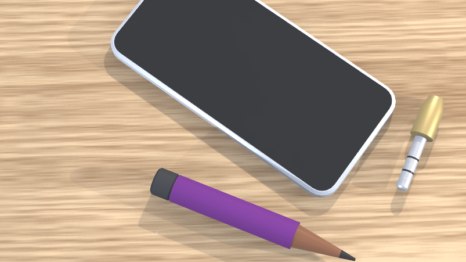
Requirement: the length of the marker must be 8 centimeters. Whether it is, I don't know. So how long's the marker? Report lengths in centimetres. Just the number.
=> 11
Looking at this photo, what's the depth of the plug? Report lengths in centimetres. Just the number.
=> 57
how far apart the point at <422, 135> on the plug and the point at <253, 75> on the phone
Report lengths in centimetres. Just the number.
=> 9
